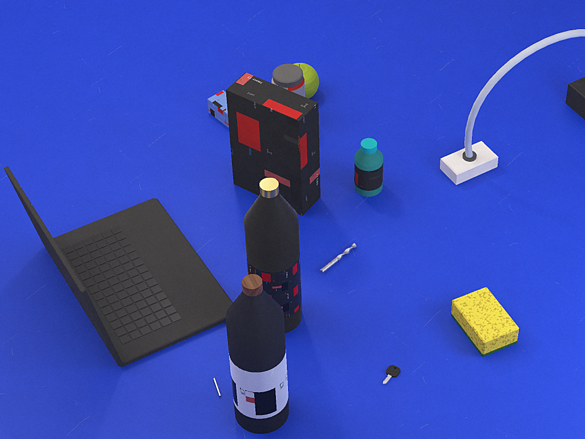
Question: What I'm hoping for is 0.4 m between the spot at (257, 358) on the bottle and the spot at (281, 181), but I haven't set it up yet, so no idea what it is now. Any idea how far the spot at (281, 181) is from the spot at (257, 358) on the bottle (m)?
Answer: 0.53 m.

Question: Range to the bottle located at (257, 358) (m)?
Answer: 2.07 m.

